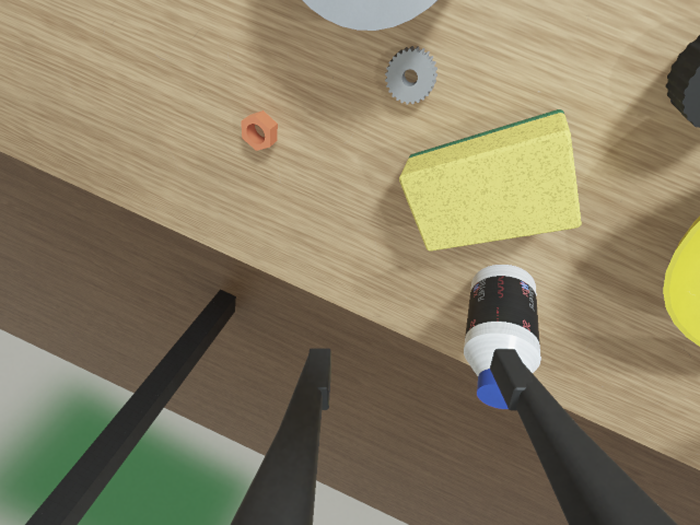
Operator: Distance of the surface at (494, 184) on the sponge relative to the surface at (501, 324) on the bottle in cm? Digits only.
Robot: 10.3
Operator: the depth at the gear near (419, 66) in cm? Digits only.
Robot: 22.9
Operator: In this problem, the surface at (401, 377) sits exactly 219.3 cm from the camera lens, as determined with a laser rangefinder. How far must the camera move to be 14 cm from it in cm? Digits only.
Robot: 205.3
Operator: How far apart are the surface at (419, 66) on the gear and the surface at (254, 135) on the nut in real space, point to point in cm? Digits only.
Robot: 14.7
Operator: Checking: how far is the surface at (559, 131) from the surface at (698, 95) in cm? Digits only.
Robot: 6.1
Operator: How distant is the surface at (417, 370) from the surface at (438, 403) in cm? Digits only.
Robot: 33.3
